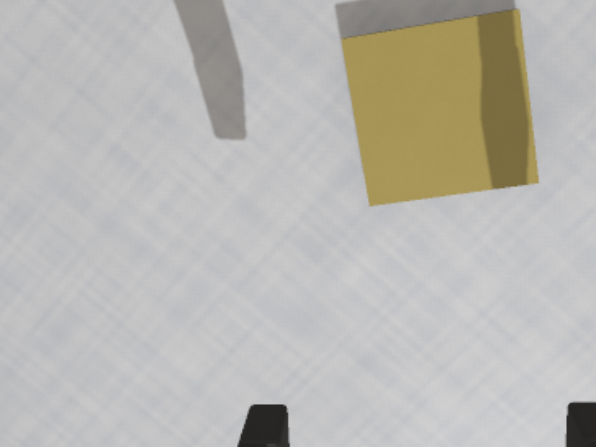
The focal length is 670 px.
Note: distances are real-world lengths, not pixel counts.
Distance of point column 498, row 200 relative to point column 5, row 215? 15 centimetres
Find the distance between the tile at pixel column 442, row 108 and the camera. 17 centimetres
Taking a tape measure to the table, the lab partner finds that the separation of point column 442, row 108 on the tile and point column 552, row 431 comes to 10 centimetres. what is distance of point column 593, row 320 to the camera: 18 centimetres
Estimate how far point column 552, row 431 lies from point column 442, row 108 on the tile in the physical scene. 10 centimetres
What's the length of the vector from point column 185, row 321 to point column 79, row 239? 4 centimetres
